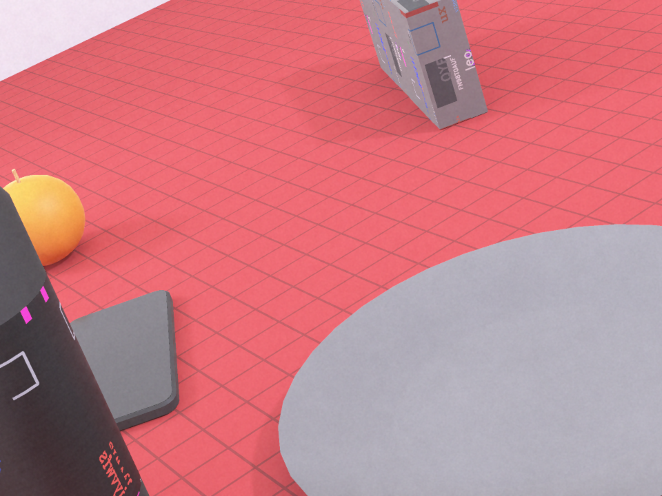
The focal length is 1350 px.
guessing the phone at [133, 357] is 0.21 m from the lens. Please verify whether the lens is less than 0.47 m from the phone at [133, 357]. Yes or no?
no
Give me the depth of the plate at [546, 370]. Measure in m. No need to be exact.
0.66 m
